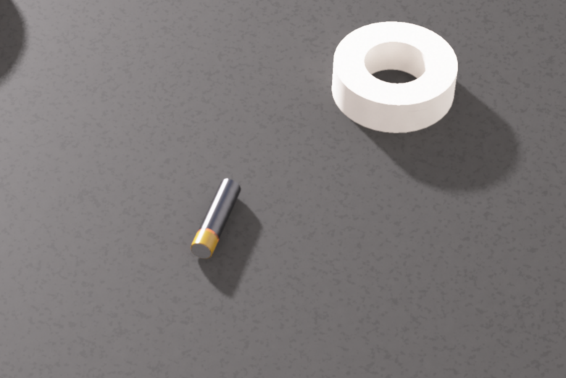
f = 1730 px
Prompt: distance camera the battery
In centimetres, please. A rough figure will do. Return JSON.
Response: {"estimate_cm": 81}

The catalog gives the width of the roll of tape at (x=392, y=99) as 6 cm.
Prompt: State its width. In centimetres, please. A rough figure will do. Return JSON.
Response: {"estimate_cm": 6}

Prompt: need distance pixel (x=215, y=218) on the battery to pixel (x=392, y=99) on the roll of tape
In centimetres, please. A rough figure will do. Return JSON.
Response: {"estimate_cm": 11}

